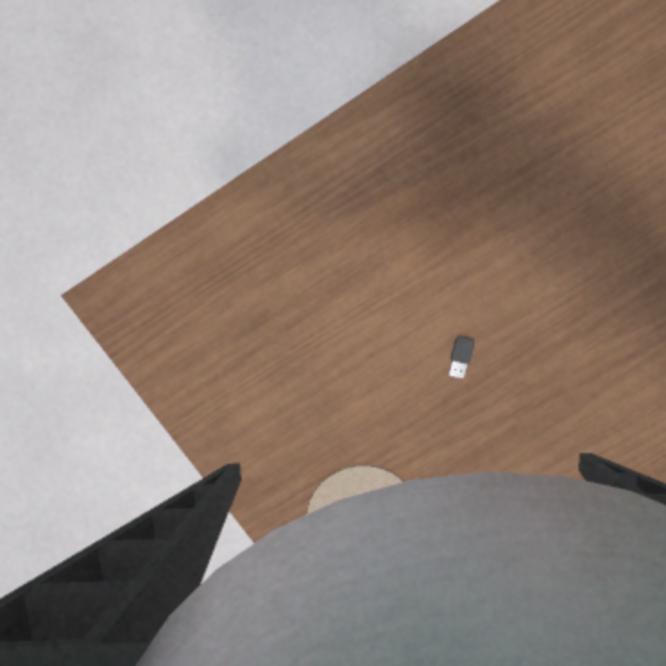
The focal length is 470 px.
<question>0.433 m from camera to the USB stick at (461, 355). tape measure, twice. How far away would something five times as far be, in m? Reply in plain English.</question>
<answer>That would be 2.165 m.</answer>
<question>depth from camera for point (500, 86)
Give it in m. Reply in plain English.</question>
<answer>The distance from the camera to point (500, 86) is 0.397 m.</answer>
